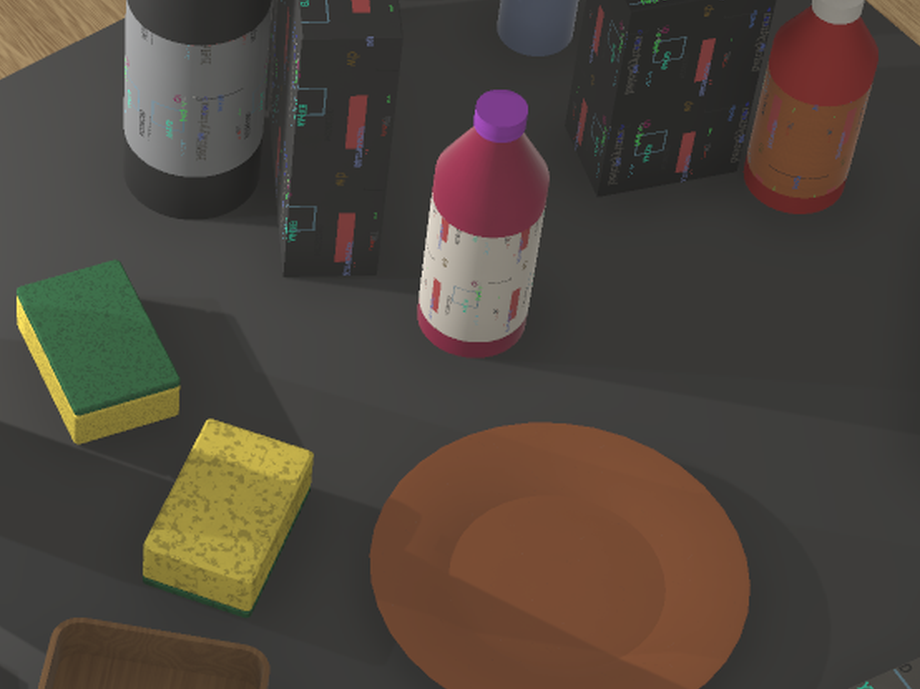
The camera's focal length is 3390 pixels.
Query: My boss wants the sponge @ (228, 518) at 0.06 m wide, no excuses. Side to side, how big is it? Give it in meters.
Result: Close to 0.07 m.
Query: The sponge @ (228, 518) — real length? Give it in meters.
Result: About 0.11 m, I think.
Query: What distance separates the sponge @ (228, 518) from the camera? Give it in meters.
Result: Somewhere near 1.96 m.
